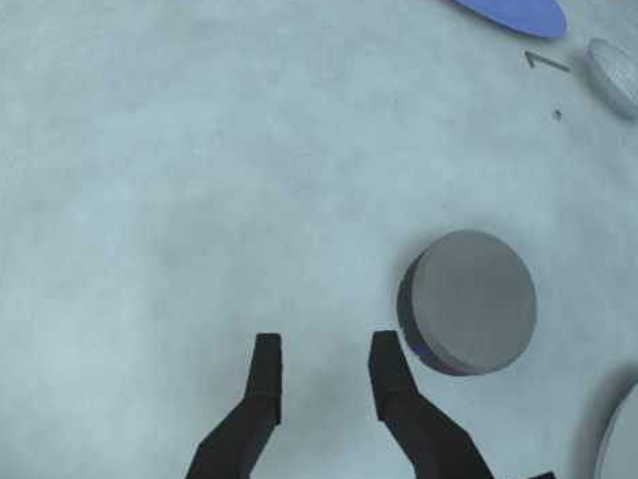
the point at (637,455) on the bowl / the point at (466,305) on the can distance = 23.1 cm.
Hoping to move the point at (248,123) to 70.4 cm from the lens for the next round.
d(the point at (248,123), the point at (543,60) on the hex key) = 34.3 cm.
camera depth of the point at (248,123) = 25.8 cm.
